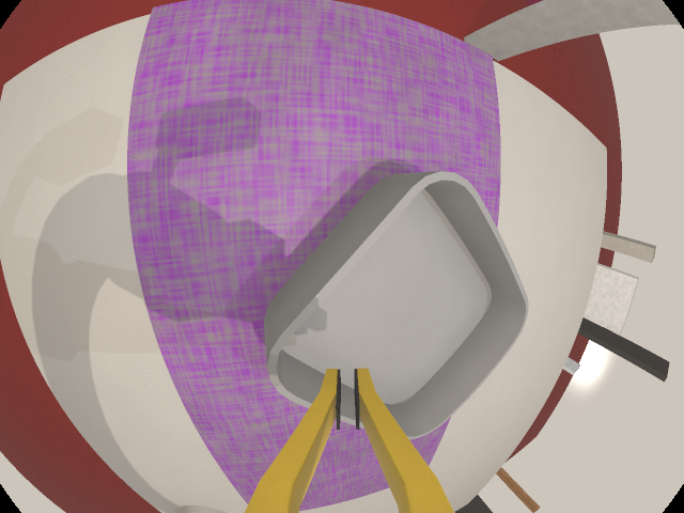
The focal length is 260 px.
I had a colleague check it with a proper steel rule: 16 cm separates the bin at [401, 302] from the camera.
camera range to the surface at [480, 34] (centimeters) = 56
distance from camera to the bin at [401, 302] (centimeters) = 16
